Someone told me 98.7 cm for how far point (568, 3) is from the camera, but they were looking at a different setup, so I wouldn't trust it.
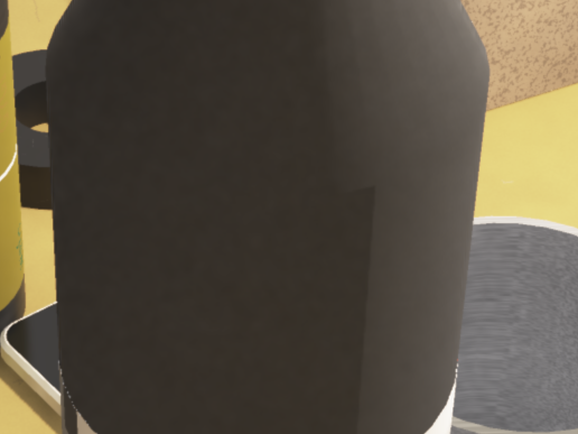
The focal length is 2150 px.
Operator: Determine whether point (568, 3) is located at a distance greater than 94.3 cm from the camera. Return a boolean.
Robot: false
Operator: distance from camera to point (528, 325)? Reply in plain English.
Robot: Somewhere near 63.2 cm.
